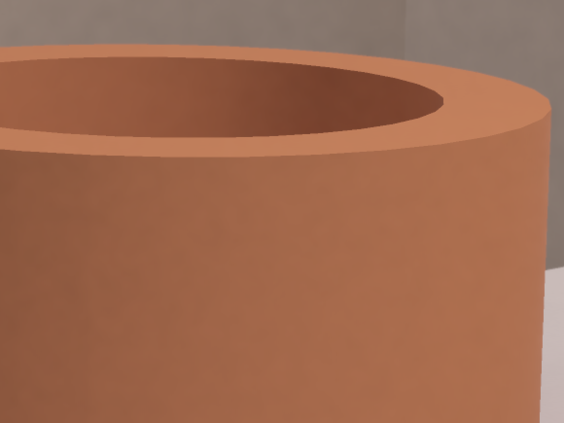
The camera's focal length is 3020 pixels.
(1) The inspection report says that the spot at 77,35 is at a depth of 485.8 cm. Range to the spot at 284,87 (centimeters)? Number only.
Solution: 44.7
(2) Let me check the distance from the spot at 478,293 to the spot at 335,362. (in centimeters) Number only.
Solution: 2.4
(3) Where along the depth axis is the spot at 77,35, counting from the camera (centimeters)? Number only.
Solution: 485.8
